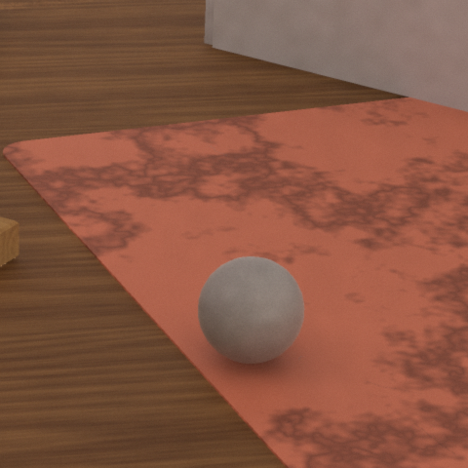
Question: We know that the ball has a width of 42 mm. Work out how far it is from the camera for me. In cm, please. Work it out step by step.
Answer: Real span = 4.2 cm (your figure)
Opposite edges: (198, 310), (303, 310)
Span in pixels = 303 - 198 = 105 px
Focal length ≈ 2120 px
Distance = focal length * real span / span in pixels = 2120 * 4.2 / 105 = 84.8 cm
